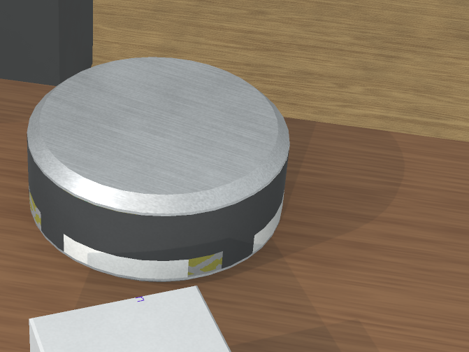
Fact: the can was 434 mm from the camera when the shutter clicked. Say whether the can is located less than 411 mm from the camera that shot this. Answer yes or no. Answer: no
